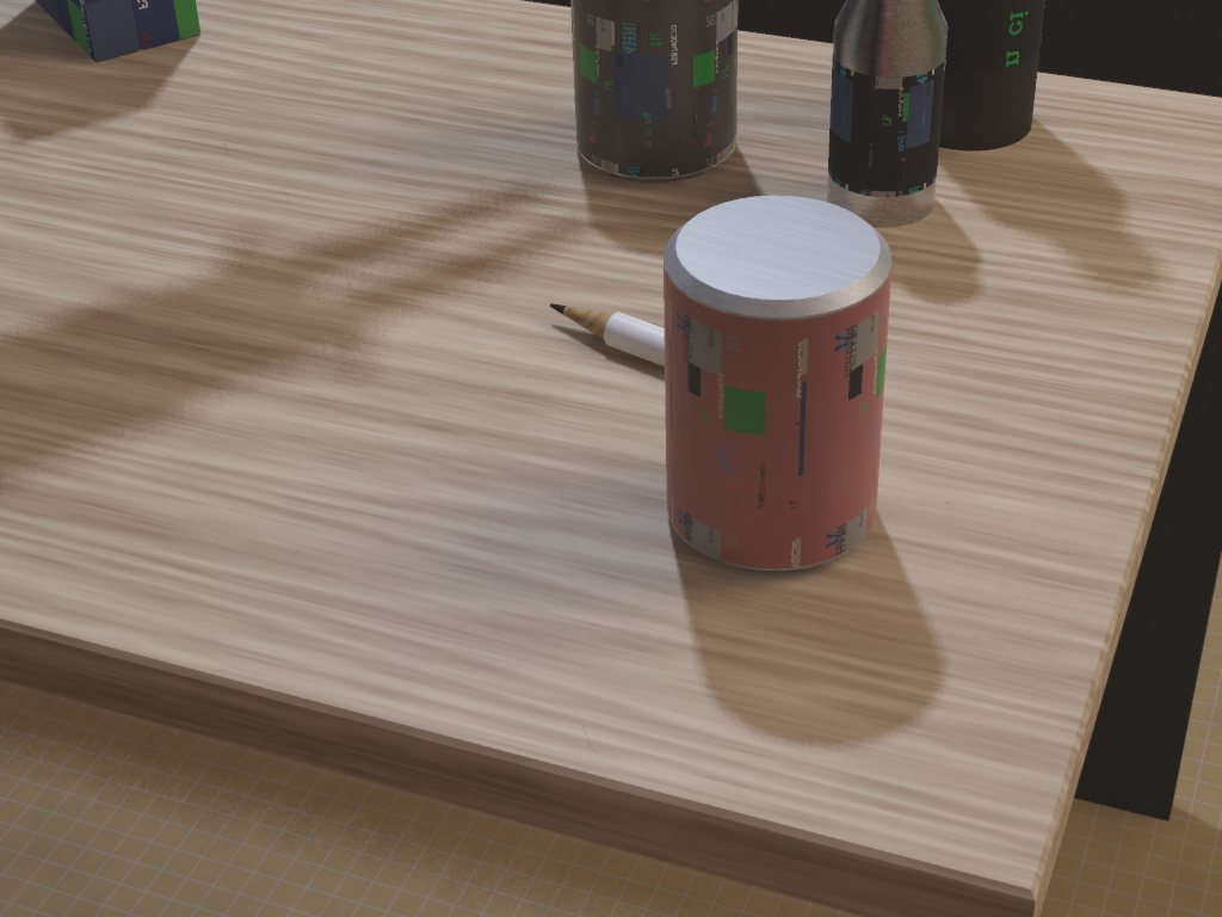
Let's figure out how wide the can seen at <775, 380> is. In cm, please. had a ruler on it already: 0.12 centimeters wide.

That 0.12 centimeters doesn't fit this picture. I'd estimate 7.2 centimeters.

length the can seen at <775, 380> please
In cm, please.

12.6 centimeters

